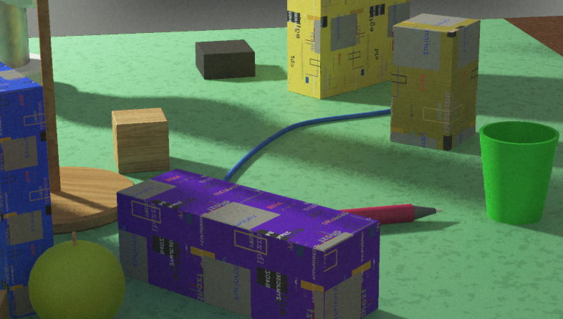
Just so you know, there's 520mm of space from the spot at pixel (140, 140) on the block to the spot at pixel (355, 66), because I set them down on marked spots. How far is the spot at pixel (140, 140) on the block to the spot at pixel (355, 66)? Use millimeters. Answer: 520 millimetres
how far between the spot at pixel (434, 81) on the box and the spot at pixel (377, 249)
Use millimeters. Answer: 547 millimetres
